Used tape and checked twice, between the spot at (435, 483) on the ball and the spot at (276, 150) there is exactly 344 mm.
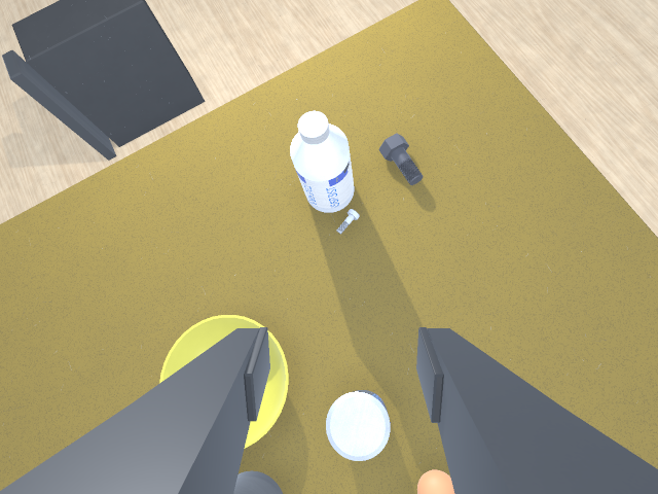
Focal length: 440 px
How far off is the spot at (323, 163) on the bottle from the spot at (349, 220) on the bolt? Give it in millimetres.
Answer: Going straight from the spot at (349, 220) on the bolt to the spot at (323, 163) on the bottle covers 87 mm.
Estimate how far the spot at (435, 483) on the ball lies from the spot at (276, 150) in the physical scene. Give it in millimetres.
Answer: From the spot at (435, 483) on the ball to the spot at (276, 150) it is 344 mm.
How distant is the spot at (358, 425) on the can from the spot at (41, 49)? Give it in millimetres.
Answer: Measured point to point, the spot at (358, 425) on the can and the spot at (41, 49) are 1115 mm apart.
